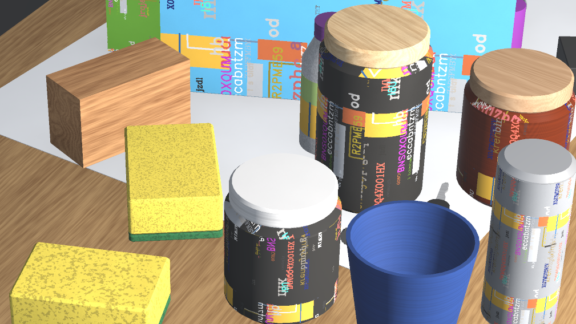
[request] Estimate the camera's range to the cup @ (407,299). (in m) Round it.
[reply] 1.01
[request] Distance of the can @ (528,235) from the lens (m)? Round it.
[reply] 1.04
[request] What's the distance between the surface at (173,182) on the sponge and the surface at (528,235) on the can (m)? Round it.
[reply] 0.28
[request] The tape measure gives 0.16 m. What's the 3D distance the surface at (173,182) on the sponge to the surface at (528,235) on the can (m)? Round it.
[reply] 0.16
